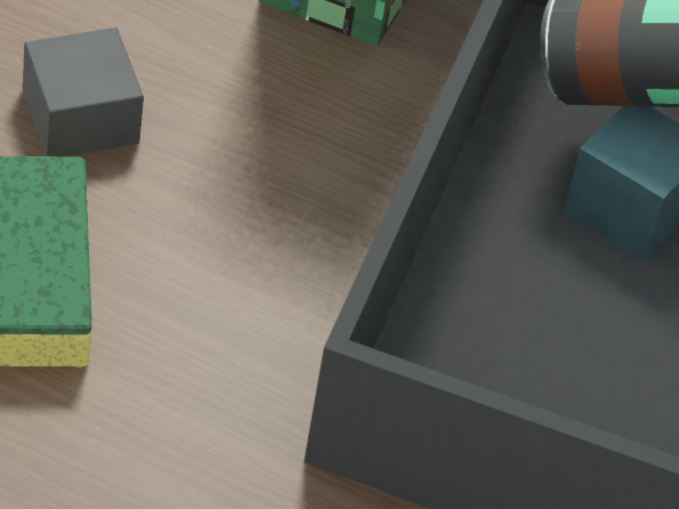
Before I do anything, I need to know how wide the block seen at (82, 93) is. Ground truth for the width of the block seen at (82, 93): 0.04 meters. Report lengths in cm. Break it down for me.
Real size: about 4.0 cm (your figure)
So the width is 4.0 cm.
